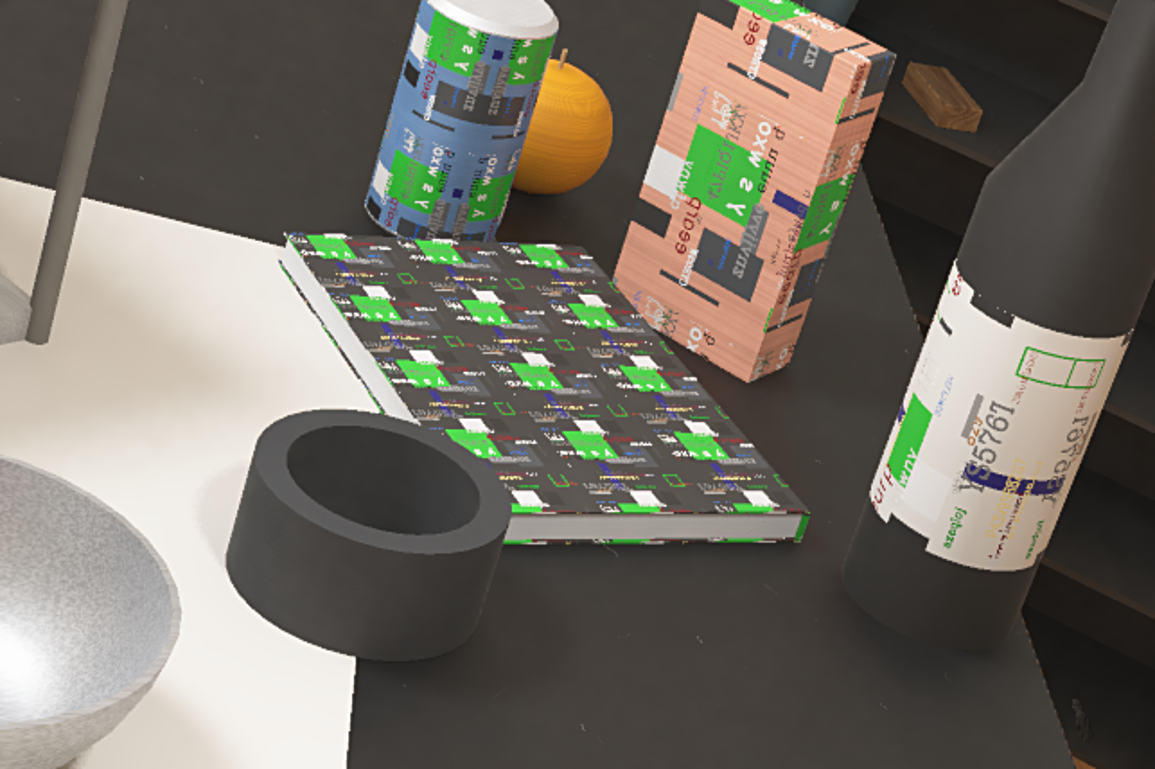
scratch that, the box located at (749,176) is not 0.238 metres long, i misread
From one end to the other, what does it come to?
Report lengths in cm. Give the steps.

Distance ≈ 140.6 cm
Edges: (687, 347), (805, 10)
Span in pixels = √((805 - 687)² + (347 - 10)²) = 357 px
Focal length ≈ 3020 px
Physical span = distance · span in pixels / focal length = 140.6 · 357 / 3020 = 16.6 cm
